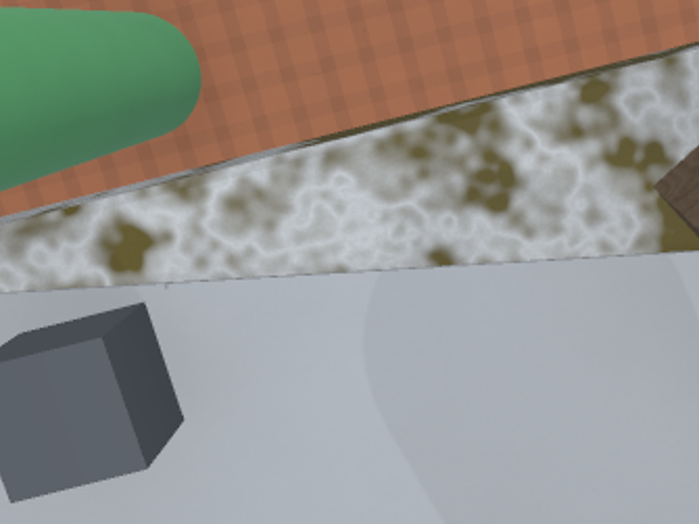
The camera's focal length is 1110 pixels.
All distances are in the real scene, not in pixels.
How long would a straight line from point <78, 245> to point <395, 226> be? 0.063 metres
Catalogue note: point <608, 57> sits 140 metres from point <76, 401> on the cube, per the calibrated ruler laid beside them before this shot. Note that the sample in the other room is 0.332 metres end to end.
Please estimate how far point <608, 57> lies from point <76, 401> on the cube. It looks closer to 0.65 metres, so I'd double-check that 140 metres.
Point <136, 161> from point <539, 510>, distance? 0.656 metres
